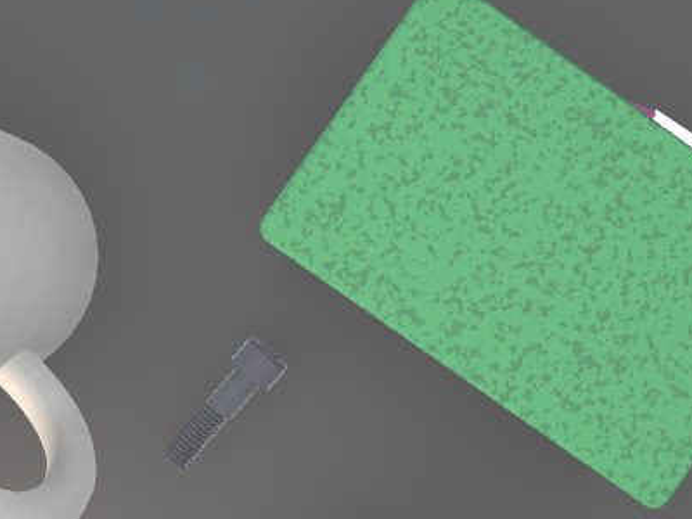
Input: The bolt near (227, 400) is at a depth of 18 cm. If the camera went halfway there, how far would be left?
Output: 9 cm
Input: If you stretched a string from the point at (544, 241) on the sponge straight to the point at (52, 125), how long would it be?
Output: about 12.3 cm
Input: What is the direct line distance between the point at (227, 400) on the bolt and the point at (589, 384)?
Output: about 8.3 cm
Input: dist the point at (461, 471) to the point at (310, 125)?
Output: about 9.5 cm
